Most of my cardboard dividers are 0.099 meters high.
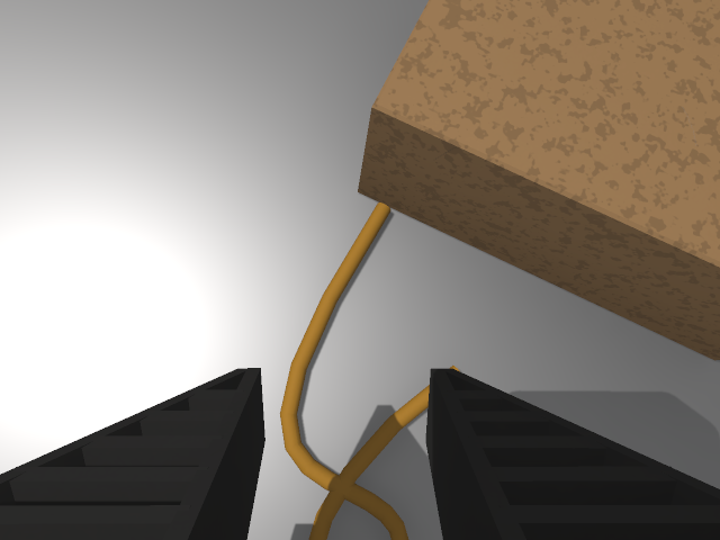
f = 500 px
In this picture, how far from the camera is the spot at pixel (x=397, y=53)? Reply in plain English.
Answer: Its depth is about 0.178 meters.
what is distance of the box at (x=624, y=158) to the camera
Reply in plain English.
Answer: Close to 0.116 meters.
